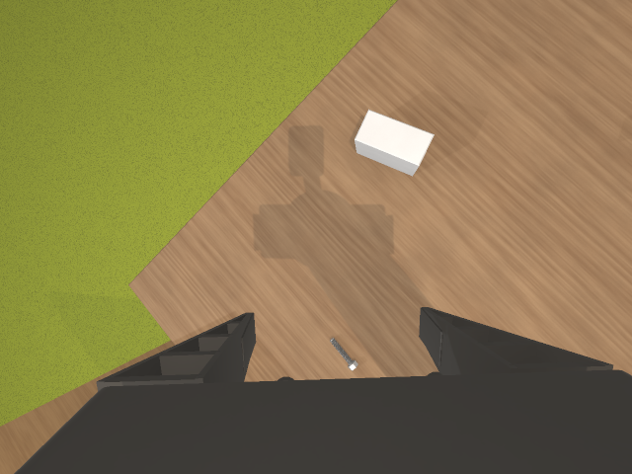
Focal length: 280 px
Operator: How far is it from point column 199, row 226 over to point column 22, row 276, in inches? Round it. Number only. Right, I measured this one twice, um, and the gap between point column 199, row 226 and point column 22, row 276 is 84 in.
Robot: 84
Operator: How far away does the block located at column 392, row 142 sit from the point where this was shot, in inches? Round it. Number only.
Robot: 13
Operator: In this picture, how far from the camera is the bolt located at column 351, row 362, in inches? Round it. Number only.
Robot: 15
